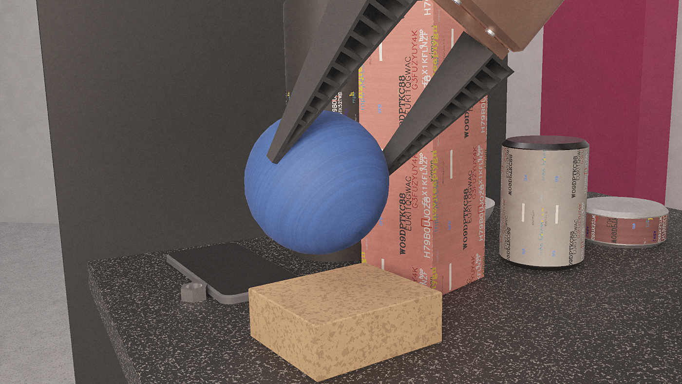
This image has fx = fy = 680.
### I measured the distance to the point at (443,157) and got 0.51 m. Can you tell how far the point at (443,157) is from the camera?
0.51 m, as you mentioned.

